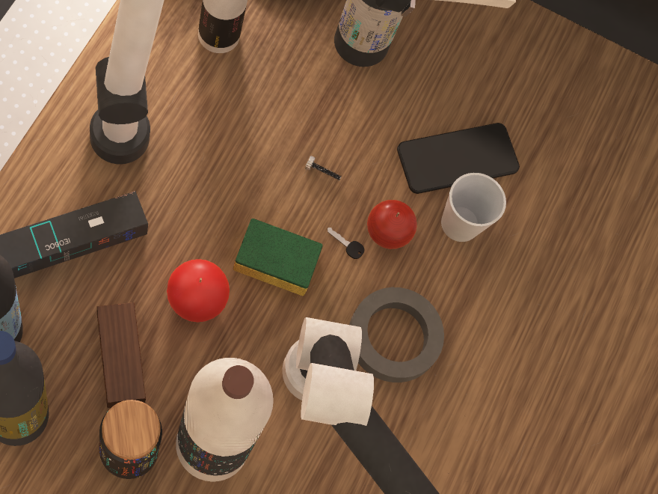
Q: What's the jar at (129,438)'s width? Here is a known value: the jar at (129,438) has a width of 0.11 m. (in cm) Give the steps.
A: True size = 11.0 cm (given)
There's nothing to calculate: the width is 11.0 cm.
